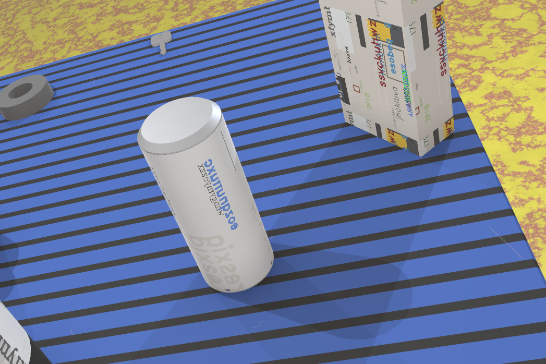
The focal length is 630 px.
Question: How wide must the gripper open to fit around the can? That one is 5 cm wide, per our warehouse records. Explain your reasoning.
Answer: Physical span ≈ 5.0 cm (your figure)
So the width is 5.0 cm.
